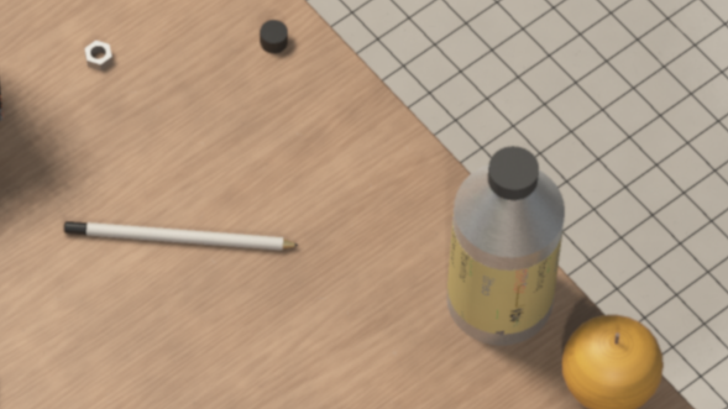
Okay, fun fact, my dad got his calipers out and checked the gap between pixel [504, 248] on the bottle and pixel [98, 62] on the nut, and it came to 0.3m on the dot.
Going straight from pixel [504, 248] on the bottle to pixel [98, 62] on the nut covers 0.3m.
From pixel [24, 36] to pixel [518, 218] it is 0.4m.
